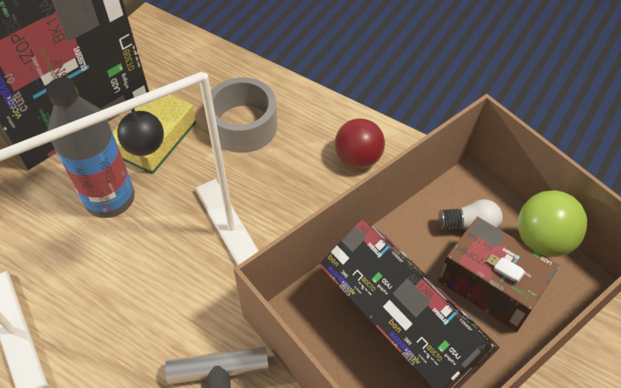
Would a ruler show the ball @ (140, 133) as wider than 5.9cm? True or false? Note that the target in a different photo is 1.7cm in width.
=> false
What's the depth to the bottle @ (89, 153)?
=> around 75.1cm
